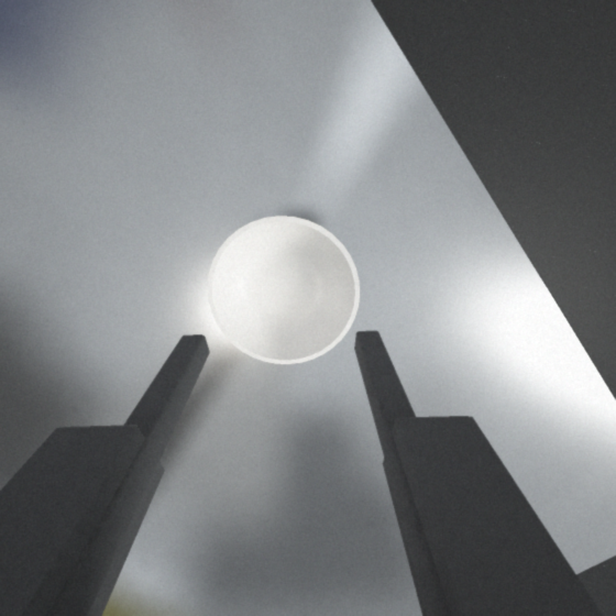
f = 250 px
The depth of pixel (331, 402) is 217 millimetres.
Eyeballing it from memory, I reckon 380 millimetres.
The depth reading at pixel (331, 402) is 217 millimetres.
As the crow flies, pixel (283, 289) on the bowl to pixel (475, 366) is 177 millimetres.
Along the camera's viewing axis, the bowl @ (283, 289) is 182 millimetres out.
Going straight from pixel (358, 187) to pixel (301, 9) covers 99 millimetres.
